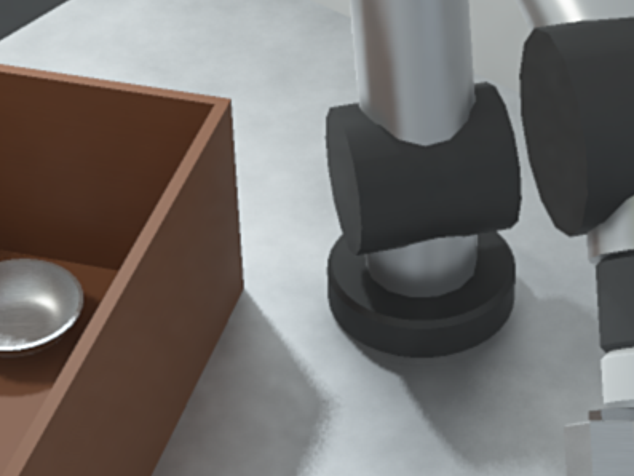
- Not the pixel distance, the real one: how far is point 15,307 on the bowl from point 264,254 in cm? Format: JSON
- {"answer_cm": 18.9}
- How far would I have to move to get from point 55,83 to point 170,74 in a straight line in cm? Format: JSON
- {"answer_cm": 30.4}
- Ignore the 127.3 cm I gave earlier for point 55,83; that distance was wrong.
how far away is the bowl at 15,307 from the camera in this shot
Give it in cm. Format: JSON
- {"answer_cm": 144.9}
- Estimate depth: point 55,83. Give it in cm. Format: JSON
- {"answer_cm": 138.7}
